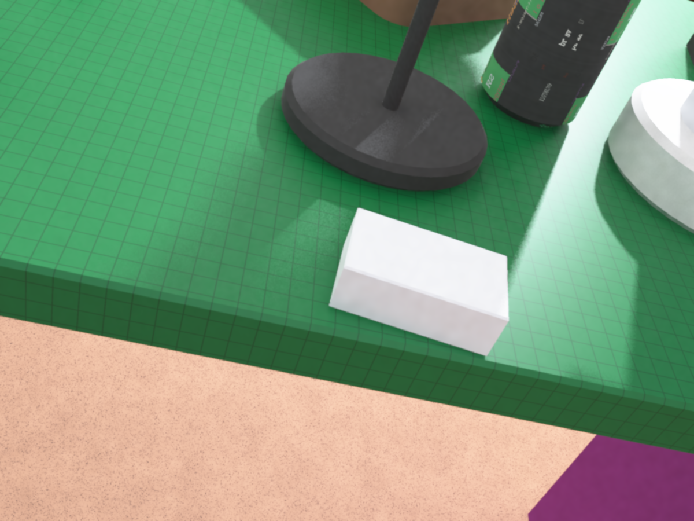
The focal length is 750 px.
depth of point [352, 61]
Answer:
About 409 millimeters.
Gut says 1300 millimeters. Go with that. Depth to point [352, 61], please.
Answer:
About 409 millimeters.
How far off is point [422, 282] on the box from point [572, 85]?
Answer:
About 205 millimeters.
